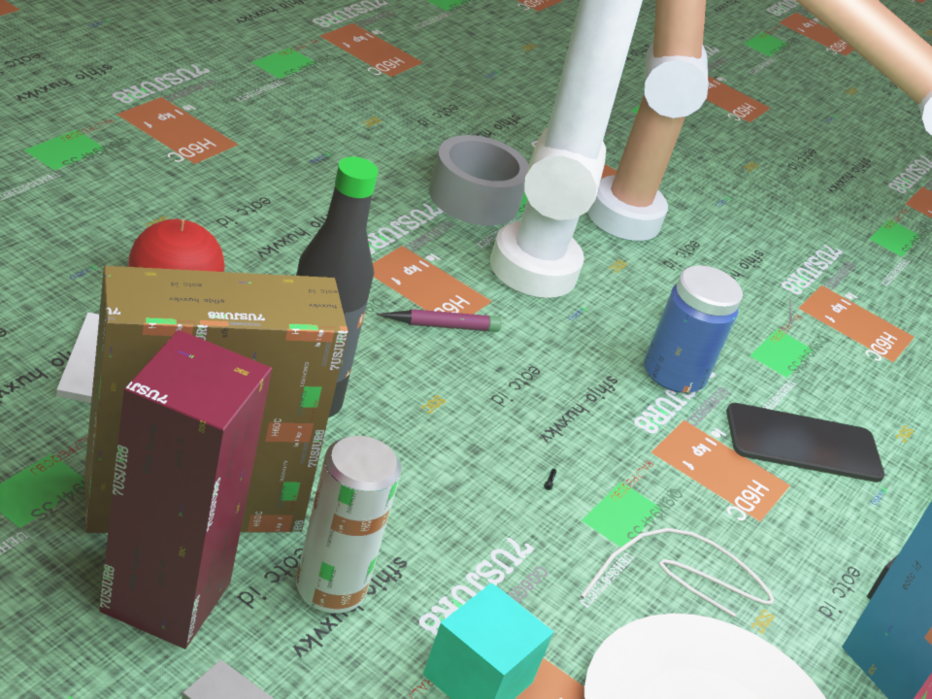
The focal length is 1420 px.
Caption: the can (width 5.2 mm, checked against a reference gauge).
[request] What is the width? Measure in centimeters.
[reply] It looks closer to 5.2 centimeters, so I'd double-check that 5.2 mm.
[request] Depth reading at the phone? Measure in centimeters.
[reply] Around 129.9 centimeters.
